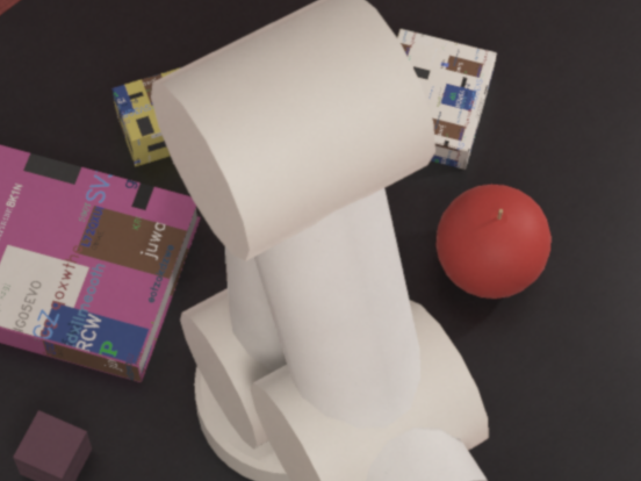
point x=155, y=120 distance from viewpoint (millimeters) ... 1209
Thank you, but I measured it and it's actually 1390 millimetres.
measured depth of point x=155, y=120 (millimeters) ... 1390
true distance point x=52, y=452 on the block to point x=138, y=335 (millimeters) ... 111
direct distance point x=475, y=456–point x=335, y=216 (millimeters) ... 419
